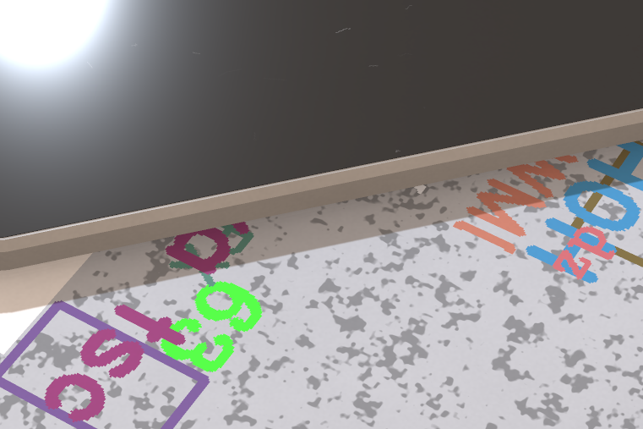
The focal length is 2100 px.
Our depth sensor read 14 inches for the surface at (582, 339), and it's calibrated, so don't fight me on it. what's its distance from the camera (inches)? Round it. 14 inches
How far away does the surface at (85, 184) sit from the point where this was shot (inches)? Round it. 14 inches
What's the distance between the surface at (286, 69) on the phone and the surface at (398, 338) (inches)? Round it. 2 inches
